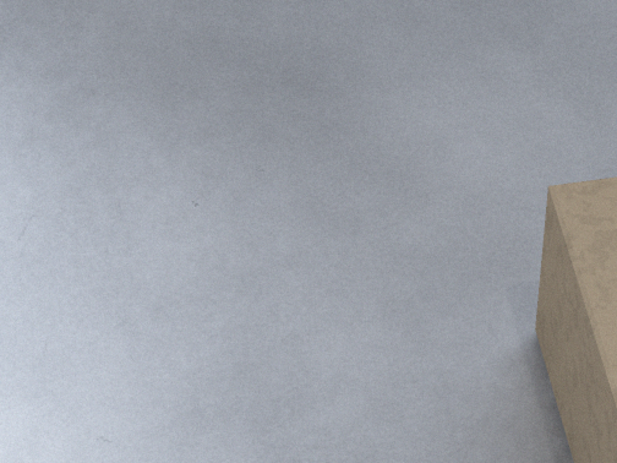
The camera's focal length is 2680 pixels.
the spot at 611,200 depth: 483 mm
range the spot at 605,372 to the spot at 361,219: 93 mm
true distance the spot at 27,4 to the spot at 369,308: 111 mm
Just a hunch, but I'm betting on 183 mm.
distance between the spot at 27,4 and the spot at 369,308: 111 mm
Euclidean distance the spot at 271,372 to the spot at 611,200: 76 mm
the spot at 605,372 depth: 459 mm
